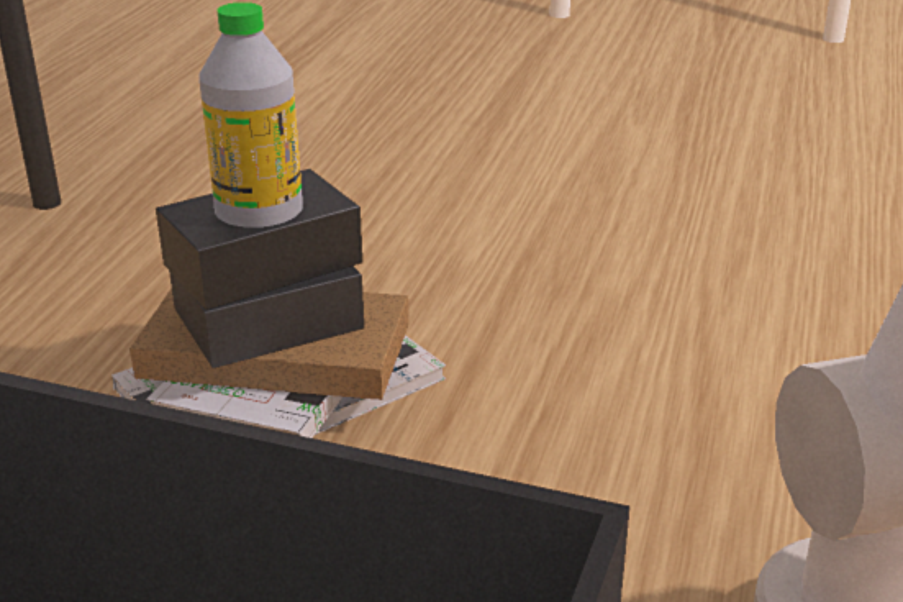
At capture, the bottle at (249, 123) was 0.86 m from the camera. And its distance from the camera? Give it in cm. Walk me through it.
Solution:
Depth ≈ 86.0 cm (as stated)
So the depth is 86.0 cm.
